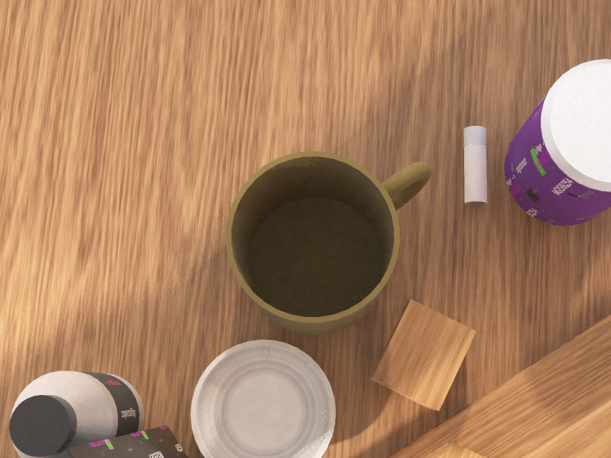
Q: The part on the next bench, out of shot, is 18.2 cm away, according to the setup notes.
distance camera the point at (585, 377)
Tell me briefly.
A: It's about 54.7 cm away.
